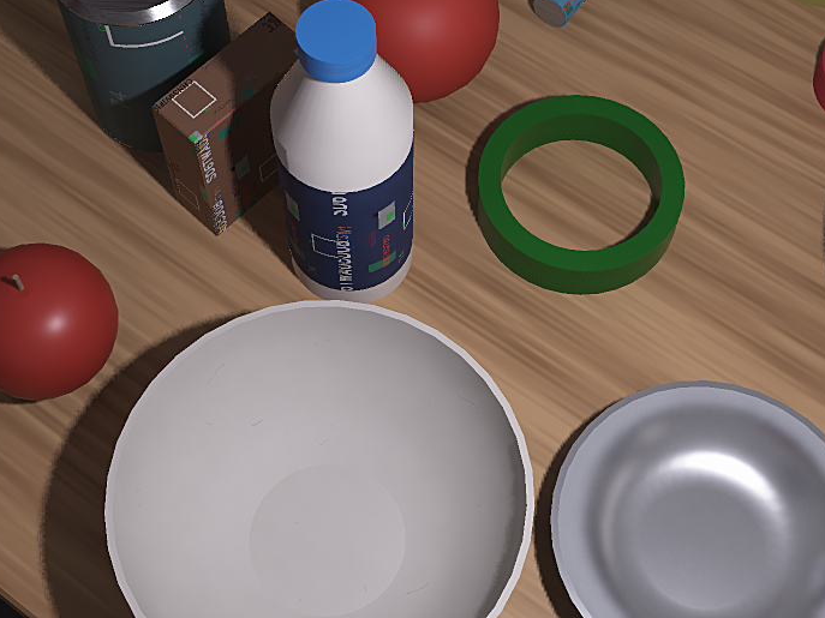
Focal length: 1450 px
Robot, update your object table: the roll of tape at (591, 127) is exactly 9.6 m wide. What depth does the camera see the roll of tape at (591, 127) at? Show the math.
9.6 m can't be right, so I'll go by the picture.
Actual size ≈ 9.6 cm
Endpoints: (478, 185), (683, 204)
Size in the image = √((683 − 478)² + (204 − 185)²) = 206 px
Distance = focal length × actual size / size in the image = 1450 × 9.6 / 206 = 67.6 cm
